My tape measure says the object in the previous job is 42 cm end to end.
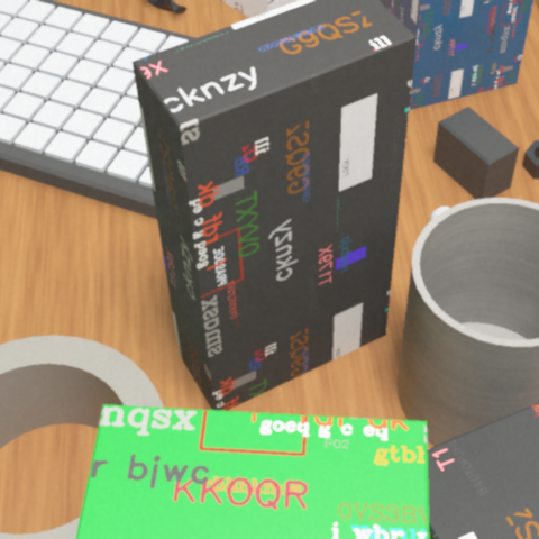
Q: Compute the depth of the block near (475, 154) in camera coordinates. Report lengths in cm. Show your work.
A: Actual size ~ 3.5 cm
Edges: (452, 179), (496, 129)
Apparent size = sqrt((496 - 452)**2 + (179 - 129)**2) = 67 px
Focal length ~ 1060 px
Distance = focal length * actual size / apparent size = 1060 * 3.5 / 67 = 55.4 cm
